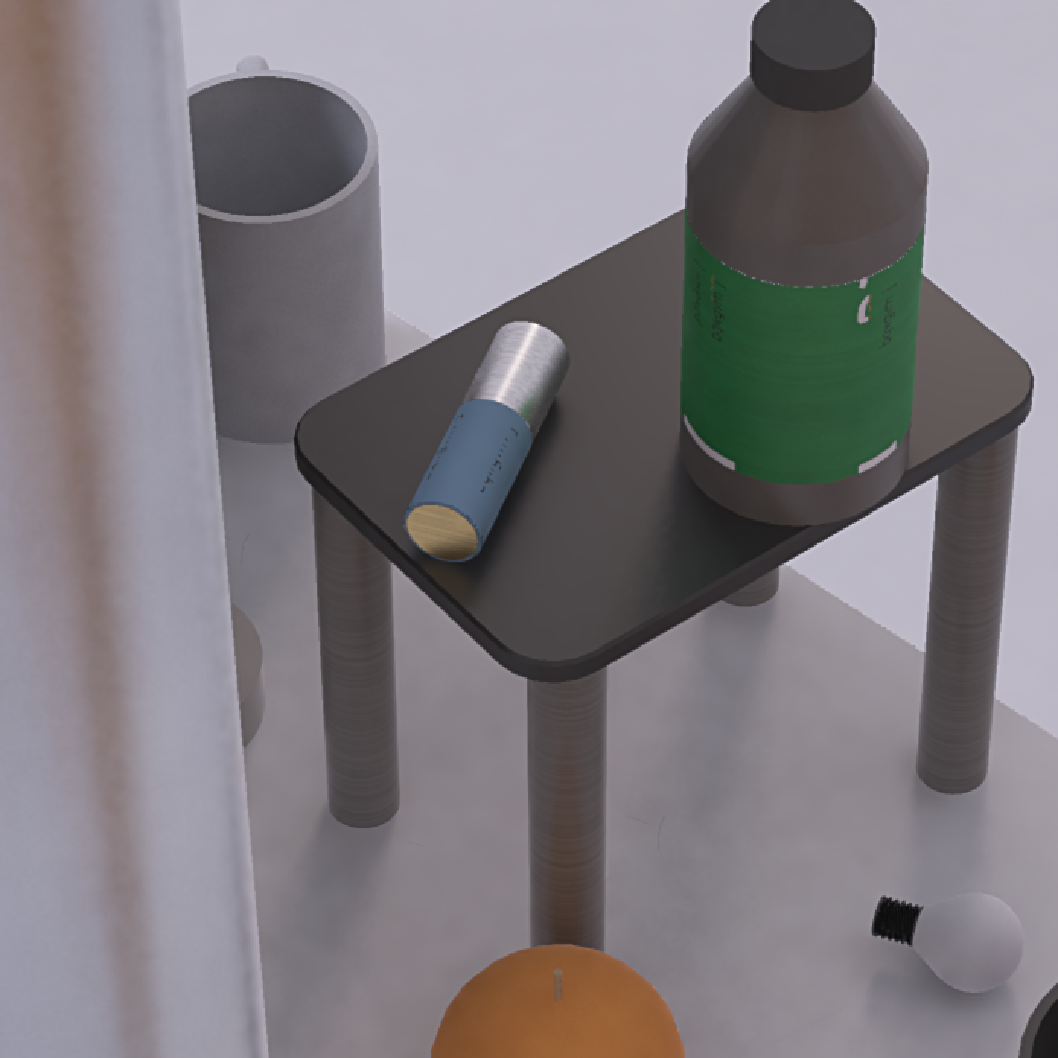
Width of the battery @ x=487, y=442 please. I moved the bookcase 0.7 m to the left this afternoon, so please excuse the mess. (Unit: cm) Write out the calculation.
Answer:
Distance ≈ 128.3 cm
Endpoints: (450, 423), (523, 459)
Apparent size = √((523 − 450)² + (459 − 423)²) = 81 px
Focal length ≈ 5030 px
Actual size = distance × apparent size ÷ focal length = 128.3 × 81 ÷ 5030 = 2.1 cm
